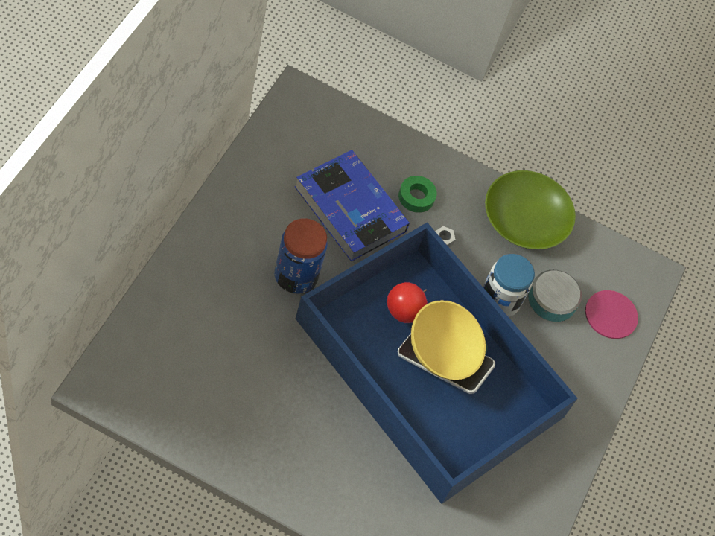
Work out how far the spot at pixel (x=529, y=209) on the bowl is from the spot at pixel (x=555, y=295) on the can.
19 centimetres
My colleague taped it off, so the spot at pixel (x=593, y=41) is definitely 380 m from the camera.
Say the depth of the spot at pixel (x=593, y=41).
380 m can't be right. It looks like about 380 centimetres.
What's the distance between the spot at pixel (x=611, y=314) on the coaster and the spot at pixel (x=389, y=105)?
139 centimetres
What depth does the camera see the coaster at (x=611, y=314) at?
232 centimetres
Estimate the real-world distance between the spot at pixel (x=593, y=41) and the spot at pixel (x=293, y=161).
168 centimetres
